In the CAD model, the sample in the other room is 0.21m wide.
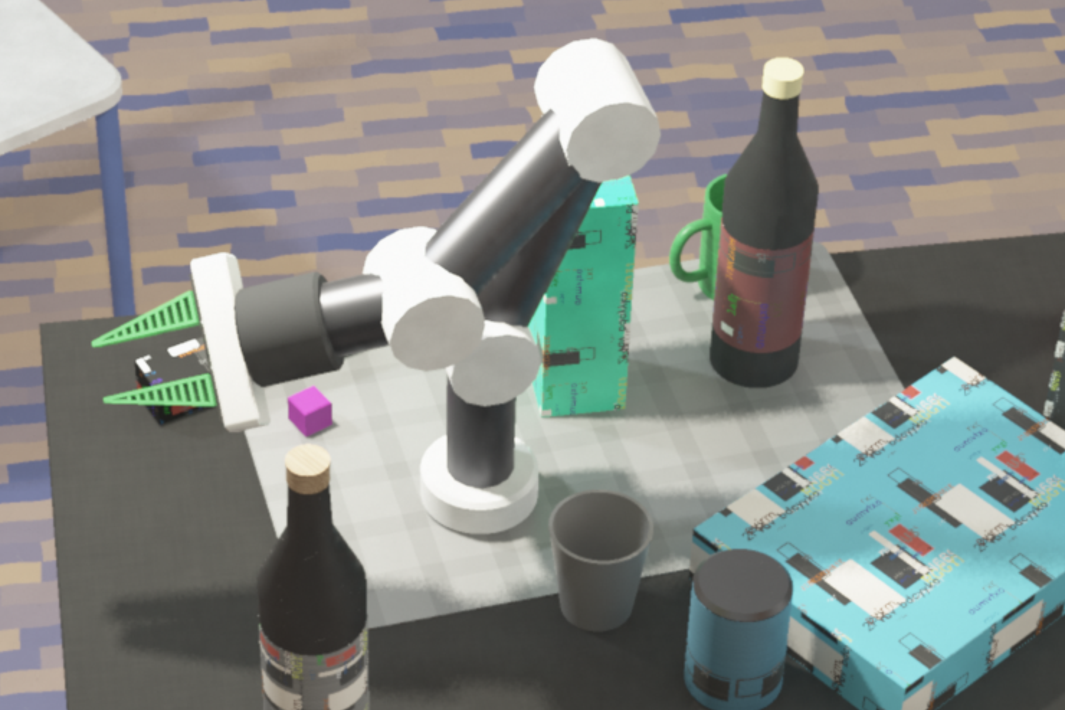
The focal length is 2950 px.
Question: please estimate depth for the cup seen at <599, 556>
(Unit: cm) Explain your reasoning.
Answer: Actual size ≈ 6.8 cm
Edges: (554, 560), (645, 560)
Apparent size = 645 − 554 = 91 px
Depth = focal length × actual size / apparent size = 2950 × 6.8 / 91 = 220.4 cm
